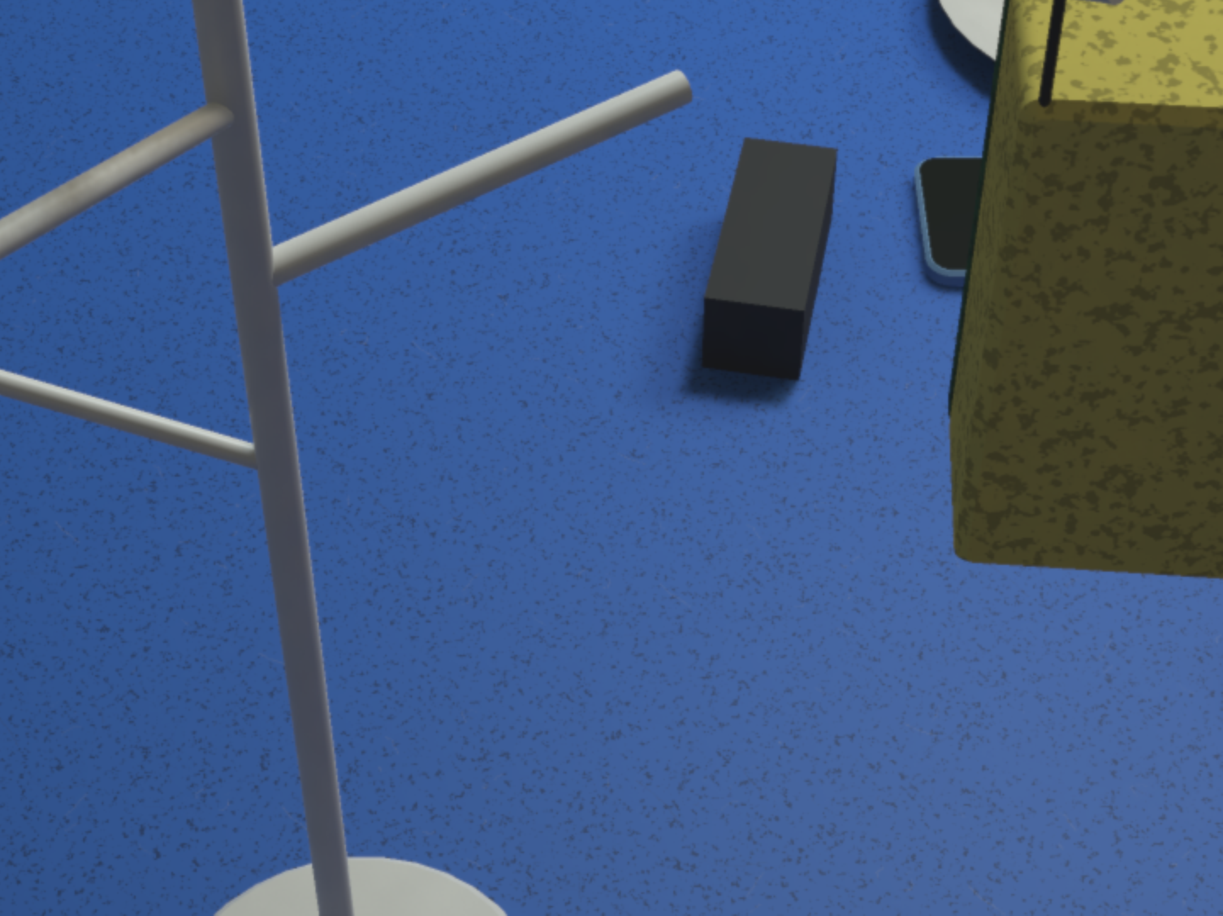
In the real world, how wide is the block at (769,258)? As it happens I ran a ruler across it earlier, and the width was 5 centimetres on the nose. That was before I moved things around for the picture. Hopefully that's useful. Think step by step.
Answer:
True size ≈ 5.0 cm (from the question)
Answer: 5.0 cm
